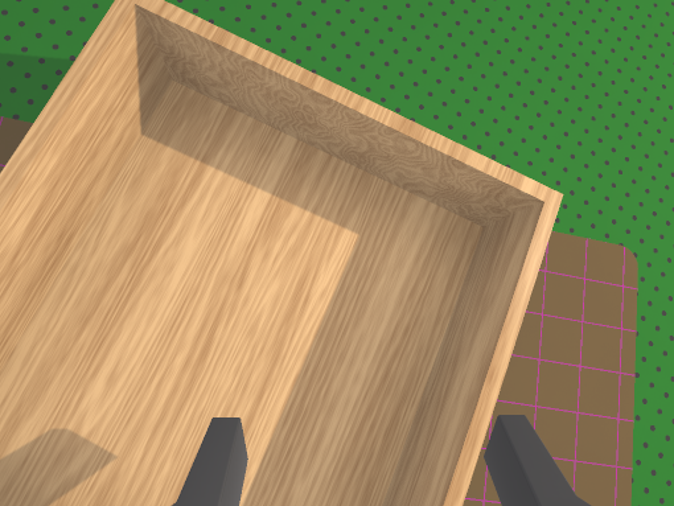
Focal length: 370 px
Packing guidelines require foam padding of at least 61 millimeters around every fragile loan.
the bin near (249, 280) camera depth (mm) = 179
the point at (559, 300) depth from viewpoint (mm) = 202
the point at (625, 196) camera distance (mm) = 218
